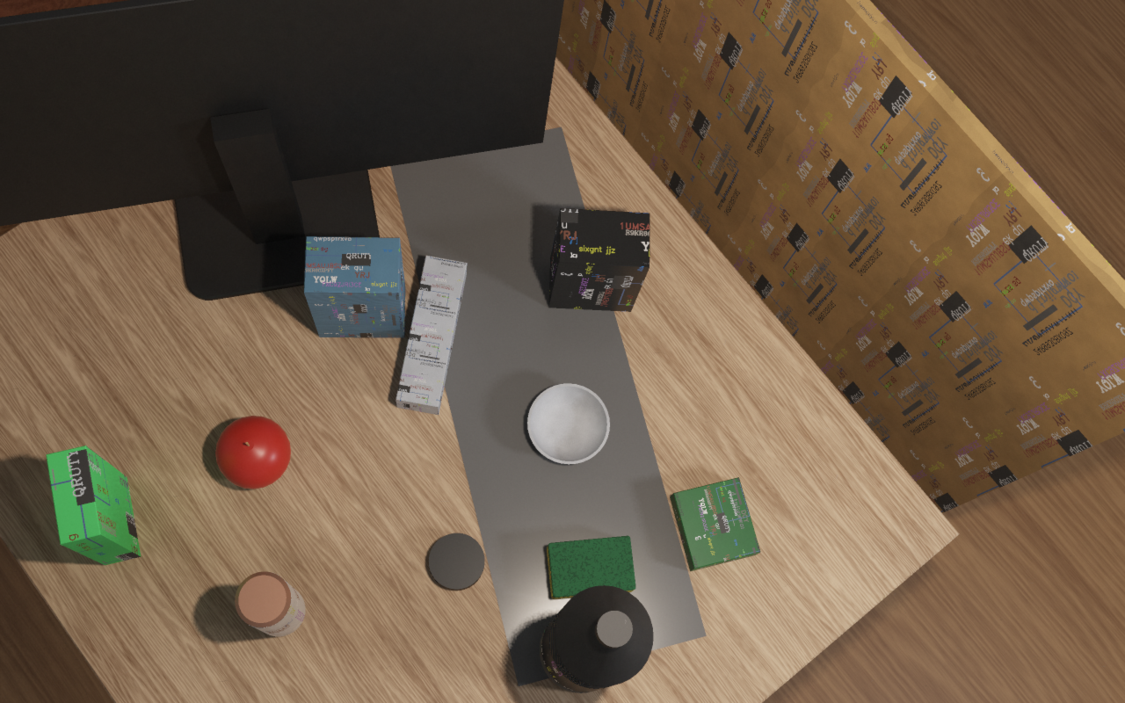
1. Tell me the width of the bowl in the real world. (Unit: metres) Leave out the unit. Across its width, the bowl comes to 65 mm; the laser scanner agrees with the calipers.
0.065
